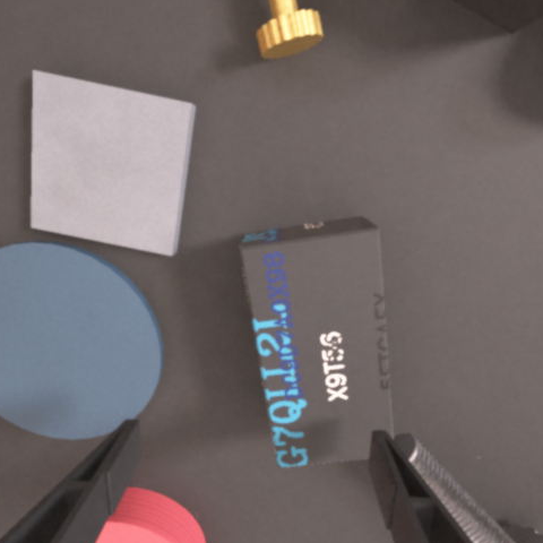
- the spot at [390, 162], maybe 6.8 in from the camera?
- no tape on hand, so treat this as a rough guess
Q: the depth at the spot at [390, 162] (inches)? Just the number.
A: 5.5
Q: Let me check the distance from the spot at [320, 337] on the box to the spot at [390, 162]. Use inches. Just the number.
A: 2.6
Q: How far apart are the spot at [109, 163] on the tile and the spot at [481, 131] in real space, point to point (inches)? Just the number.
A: 5
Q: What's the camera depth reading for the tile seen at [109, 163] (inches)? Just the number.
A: 5.4
